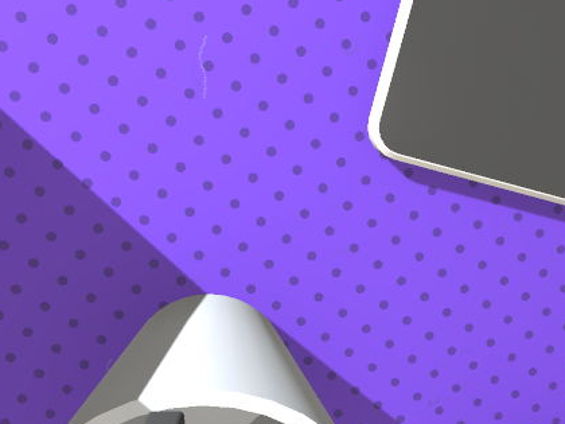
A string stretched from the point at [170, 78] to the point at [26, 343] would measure 9.2cm.
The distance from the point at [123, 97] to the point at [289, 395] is 11.2cm.
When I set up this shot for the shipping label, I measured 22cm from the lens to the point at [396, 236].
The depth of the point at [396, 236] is 22cm.
